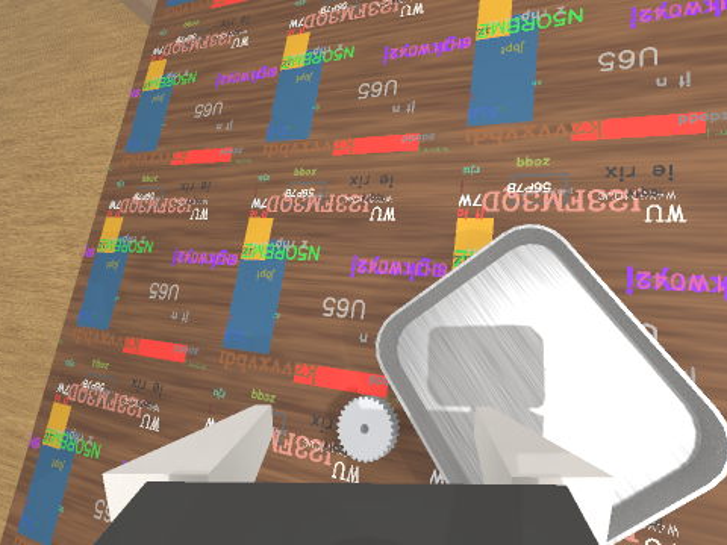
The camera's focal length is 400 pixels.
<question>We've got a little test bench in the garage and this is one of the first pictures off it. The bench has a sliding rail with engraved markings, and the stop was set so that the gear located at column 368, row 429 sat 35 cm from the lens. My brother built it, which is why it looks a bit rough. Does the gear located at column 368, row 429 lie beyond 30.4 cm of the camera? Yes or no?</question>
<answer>Yes</answer>
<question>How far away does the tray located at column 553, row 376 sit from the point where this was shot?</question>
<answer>30.7 cm</answer>
